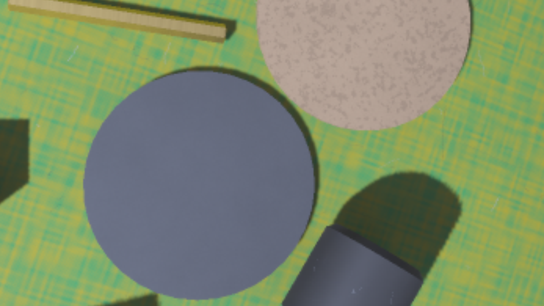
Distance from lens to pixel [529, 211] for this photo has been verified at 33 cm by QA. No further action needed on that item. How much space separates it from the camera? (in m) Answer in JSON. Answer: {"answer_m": 0.33}
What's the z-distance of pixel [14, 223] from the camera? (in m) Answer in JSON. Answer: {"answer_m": 0.293}
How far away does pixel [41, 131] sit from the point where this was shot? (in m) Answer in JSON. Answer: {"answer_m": 0.294}
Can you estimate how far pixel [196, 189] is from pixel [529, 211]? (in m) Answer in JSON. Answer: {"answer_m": 0.146}
